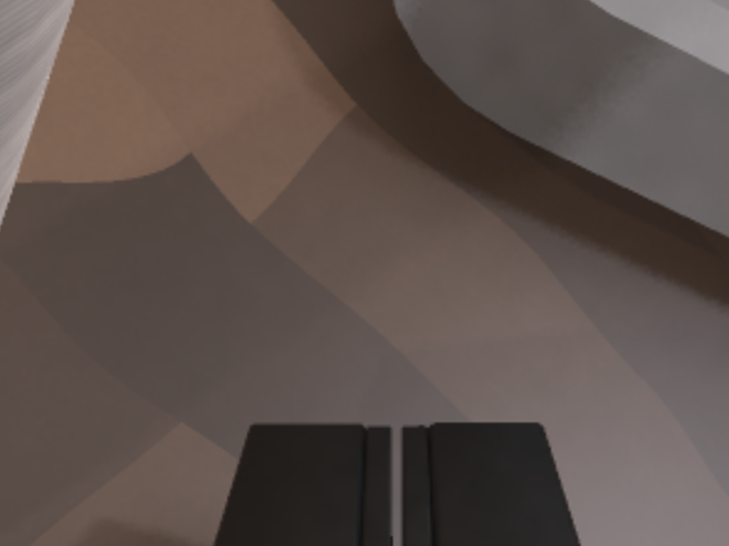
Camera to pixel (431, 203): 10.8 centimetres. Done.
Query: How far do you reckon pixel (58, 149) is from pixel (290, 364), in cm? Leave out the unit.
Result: 2.1
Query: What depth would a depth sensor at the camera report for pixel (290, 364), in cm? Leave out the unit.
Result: 9.8
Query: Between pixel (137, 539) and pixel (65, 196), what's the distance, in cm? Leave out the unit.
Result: 2.3
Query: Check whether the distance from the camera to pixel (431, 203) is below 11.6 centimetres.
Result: yep
